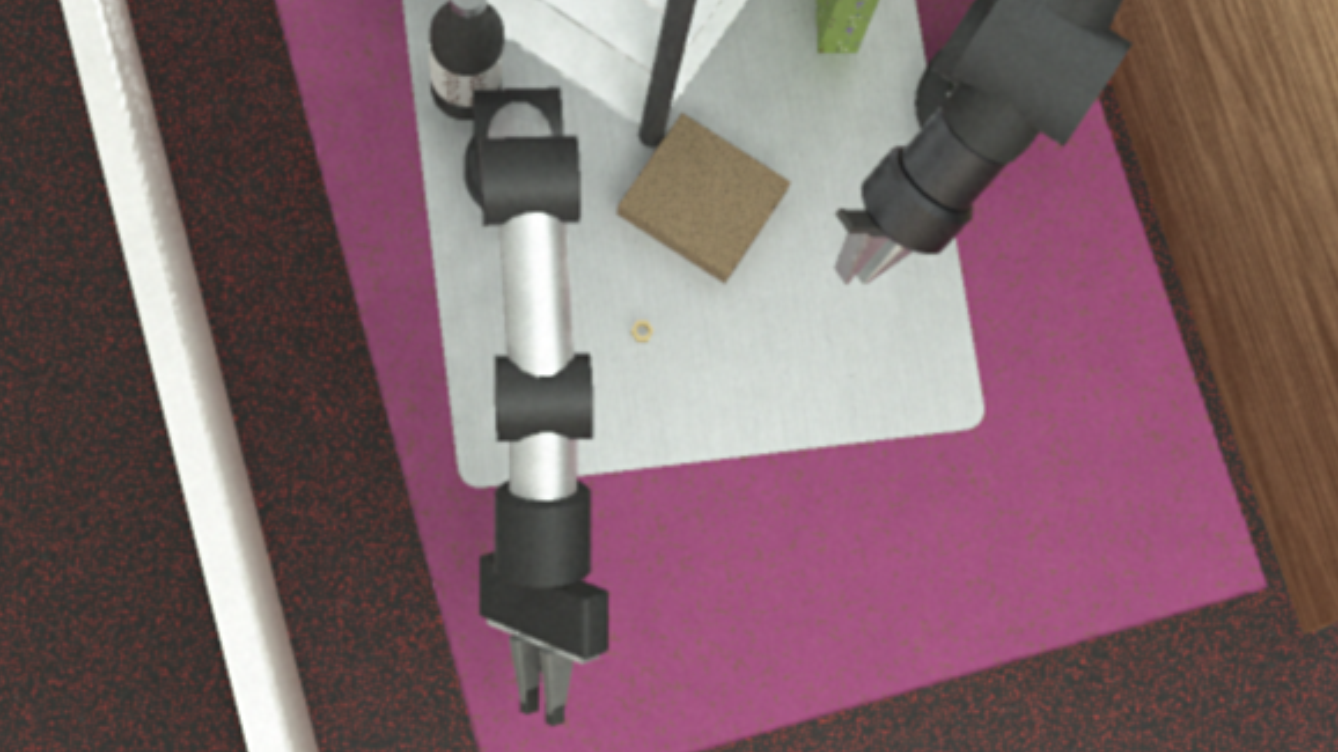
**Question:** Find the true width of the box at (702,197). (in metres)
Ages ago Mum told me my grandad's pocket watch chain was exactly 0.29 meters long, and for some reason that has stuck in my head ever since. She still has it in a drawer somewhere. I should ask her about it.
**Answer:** 0.11

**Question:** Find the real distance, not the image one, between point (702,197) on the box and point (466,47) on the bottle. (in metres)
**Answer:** 0.25

